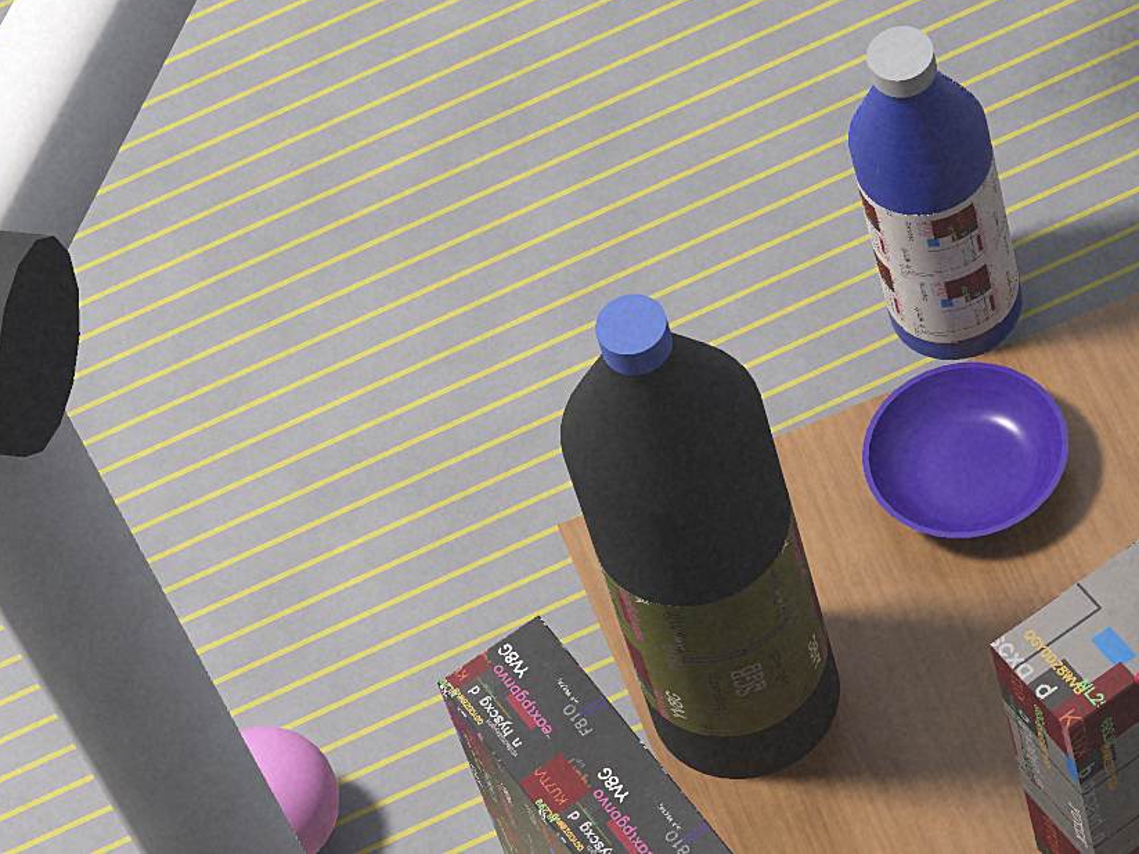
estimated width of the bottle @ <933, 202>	0.06 m
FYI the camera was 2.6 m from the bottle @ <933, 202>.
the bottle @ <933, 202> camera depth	2.6 m
